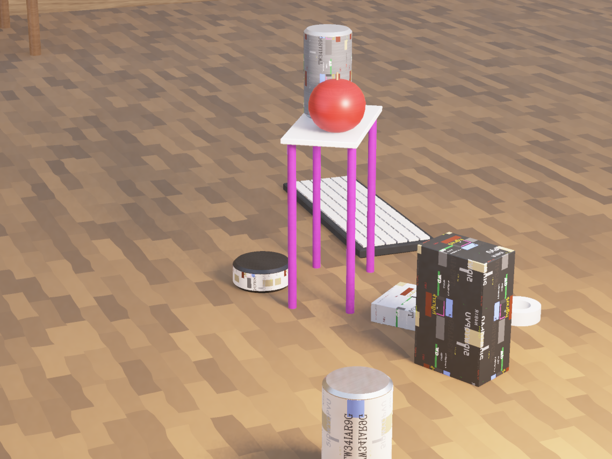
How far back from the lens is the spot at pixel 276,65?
~330 cm
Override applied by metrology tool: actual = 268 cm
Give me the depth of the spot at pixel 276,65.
268 cm
